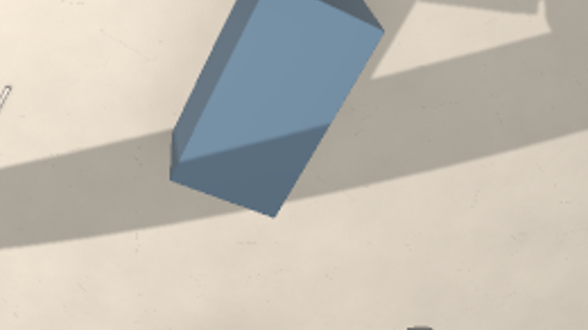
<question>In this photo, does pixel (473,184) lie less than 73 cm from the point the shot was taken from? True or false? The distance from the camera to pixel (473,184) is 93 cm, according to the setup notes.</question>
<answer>False.</answer>
